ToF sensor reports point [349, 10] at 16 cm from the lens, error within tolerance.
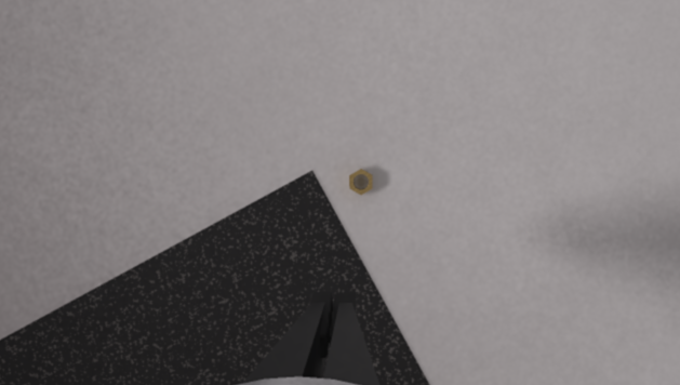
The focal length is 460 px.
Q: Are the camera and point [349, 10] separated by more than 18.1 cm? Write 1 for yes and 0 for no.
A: 0
